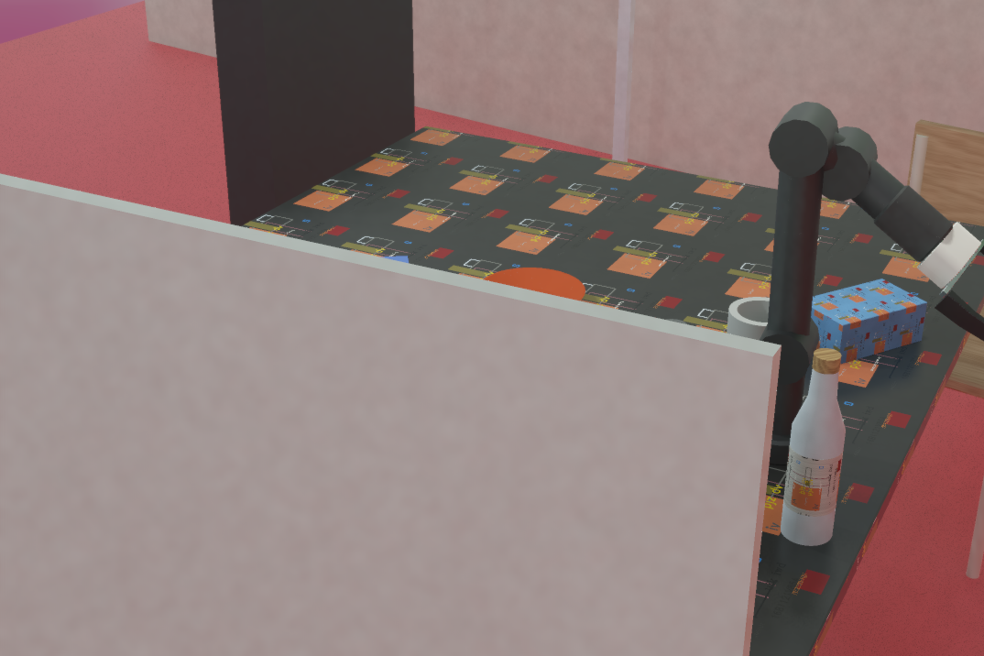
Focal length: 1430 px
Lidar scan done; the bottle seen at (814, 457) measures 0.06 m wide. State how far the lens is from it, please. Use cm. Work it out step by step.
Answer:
Actual size ≈ 6.0 cm (your figure)
Edge pixels: (790, 443), (842, 450)
Size in pixels = √((842 - 790)² + (450 - 443)²) = 52 px
Distance = focal length × actual size / size in pixels = 1430 × 6.0 / 52 = 165.0 cm
